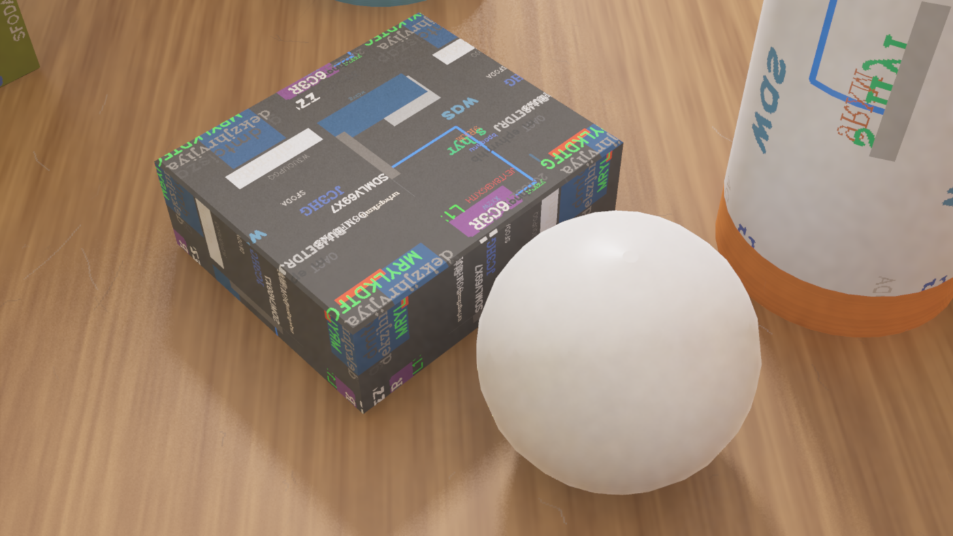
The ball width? 5.4 centimeters
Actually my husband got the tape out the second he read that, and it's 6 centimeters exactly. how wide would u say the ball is 6 centimeters
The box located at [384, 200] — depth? 28.9 centimeters
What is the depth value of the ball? 22.8 centimeters
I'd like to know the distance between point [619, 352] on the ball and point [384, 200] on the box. 8.7 centimeters
